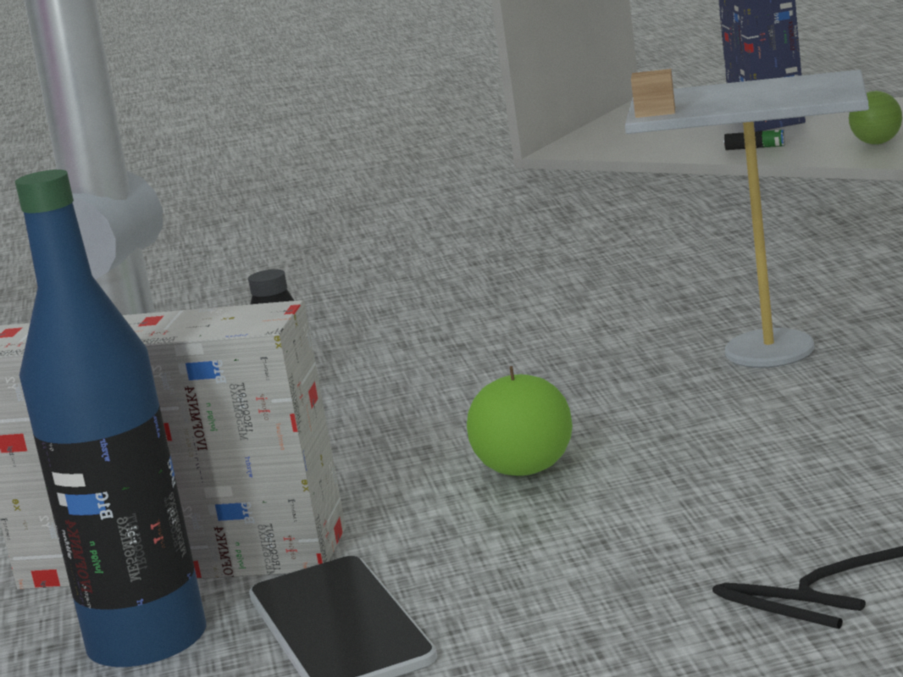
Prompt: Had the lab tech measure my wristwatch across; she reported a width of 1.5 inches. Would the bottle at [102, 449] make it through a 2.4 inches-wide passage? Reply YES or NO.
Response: NO.

